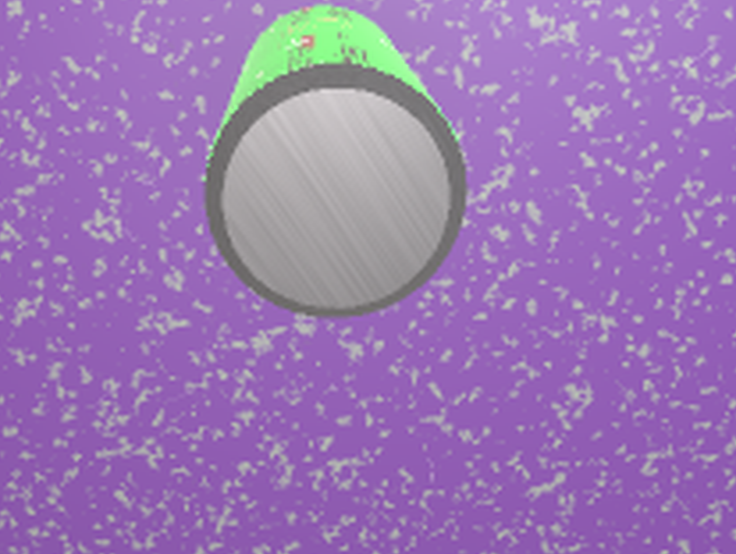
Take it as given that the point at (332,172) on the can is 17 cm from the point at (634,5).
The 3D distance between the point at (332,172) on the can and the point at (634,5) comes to 17 cm.
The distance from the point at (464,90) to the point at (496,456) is 14 cm.
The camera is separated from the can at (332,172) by 18 cm.
